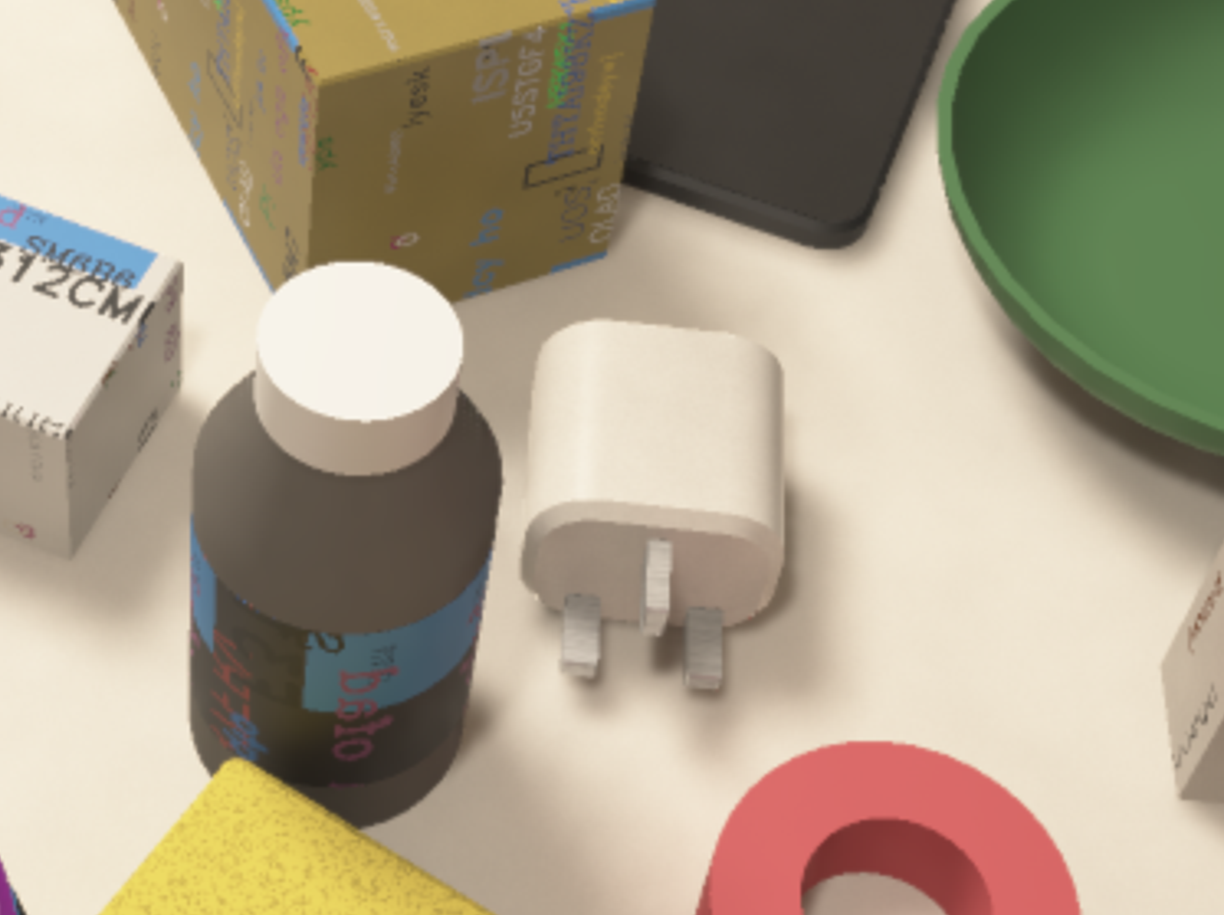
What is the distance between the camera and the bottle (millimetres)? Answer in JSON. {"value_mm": 395}
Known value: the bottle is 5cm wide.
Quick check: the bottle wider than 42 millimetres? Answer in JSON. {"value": true}
